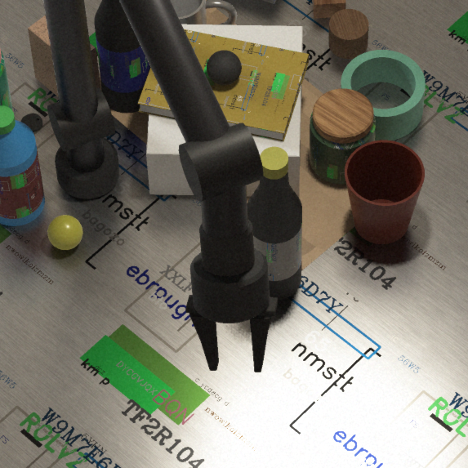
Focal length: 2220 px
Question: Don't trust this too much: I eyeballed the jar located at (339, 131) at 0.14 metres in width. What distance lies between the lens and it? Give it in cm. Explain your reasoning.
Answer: Real size ≈ 7.3 cm
Edge pixels: (309, 136), (374, 136)
Apparent size = 374 - 309 = 65 px
Depth = focal length * real size / apparent size = 2220 * 7.3 / 65 = 249.3 cm
